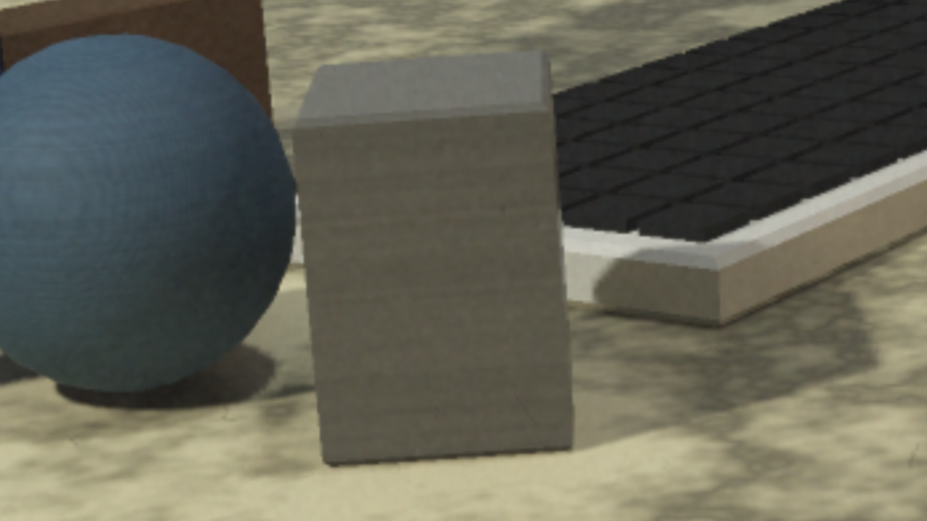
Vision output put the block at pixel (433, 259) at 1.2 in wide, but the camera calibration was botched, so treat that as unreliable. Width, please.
1.7 in.
